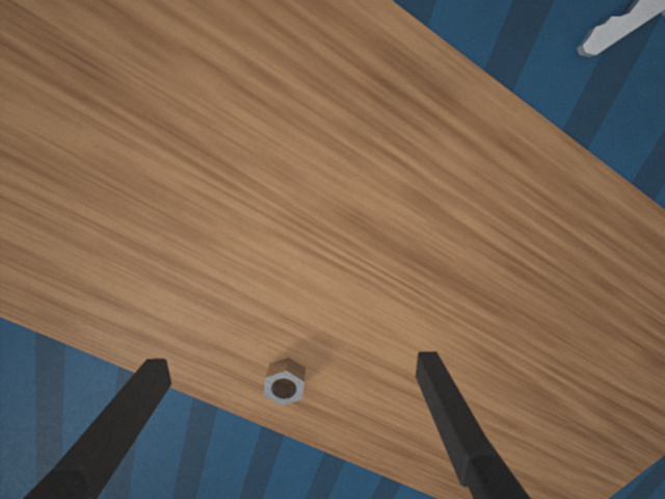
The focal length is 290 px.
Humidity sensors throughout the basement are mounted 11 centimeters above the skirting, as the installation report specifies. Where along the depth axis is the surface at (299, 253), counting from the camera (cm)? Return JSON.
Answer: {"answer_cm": 13.4}
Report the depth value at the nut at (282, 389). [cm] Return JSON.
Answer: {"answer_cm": 15.3}
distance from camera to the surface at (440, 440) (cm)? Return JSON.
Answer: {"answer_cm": 17.2}
